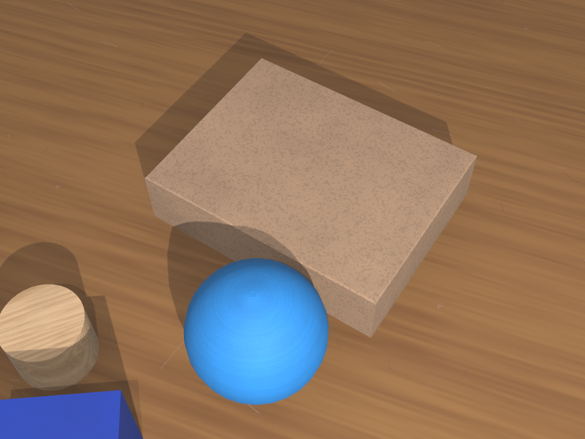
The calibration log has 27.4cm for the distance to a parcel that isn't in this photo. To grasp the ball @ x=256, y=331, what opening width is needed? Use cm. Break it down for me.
Distance from the camera ≈ 35.6 cm
Edge pixels: (196, 291), (315, 371)
Size in pixels = √((315 − 196)² + (371 − 291)²) = 143 px
Focal length ≈ 800 px
Actual size = distance from the camera × size in pixels ÷ focal length = 35.6 × 143 ÷ 800 = 6.4 cm
